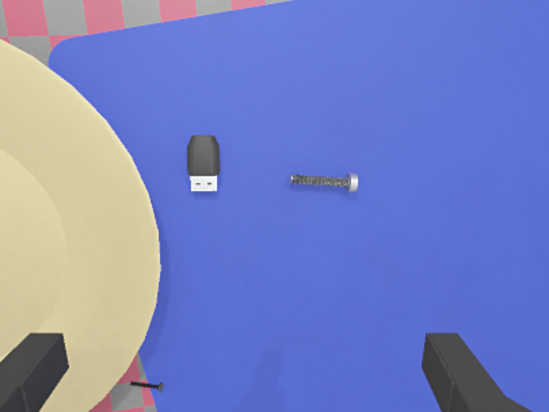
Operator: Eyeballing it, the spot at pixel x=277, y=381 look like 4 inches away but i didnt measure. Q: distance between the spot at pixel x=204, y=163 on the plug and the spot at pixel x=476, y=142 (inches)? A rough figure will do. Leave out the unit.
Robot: 7
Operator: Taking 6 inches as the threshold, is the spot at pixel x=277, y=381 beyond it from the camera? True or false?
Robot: True
